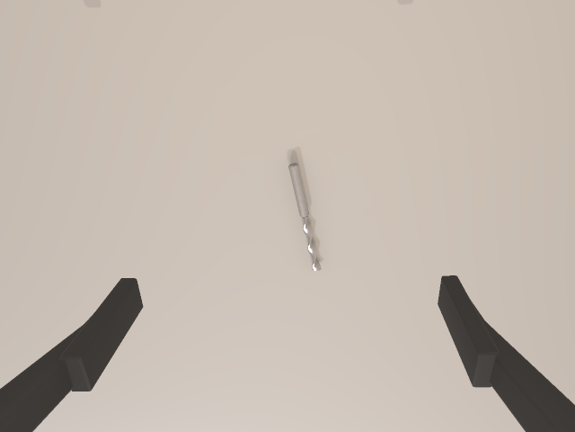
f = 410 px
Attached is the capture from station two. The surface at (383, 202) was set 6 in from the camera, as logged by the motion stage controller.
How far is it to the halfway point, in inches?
That would be 3 in.
